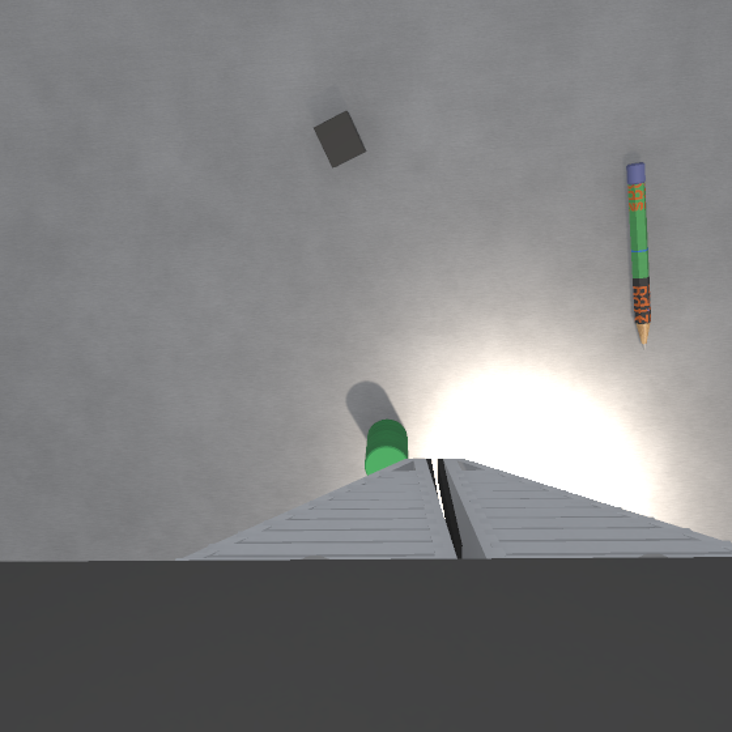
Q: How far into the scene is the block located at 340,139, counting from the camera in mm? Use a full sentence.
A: In camera coordinates, the block located at 340,139 has a depth of 387 millimeters.
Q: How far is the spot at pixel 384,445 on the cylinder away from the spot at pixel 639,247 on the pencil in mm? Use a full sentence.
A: In the real scene, the spot at pixel 384,445 on the cylinder and the spot at pixel 639,247 on the pencil are separated by 209 millimeters, point to point.
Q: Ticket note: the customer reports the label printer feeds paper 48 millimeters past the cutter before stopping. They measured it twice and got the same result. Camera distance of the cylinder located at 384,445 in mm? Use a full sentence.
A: Relative to the camera, the cylinder located at 384,445 sits at a depth of 423 millimeters.
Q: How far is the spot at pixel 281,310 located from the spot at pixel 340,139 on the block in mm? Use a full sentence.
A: The straight-line distance between the spot at pixel 340,139 on the block and the spot at pixel 281,310 is 123 millimeters.
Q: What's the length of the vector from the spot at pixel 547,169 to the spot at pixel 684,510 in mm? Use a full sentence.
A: The direct distance between the spot at pixel 547,169 and the spot at pixel 684,510 works out to 274 millimeters.
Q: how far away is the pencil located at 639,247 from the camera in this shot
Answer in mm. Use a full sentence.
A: Measured from the camera, the pencil located at 639,247 is 411 millimeters away.
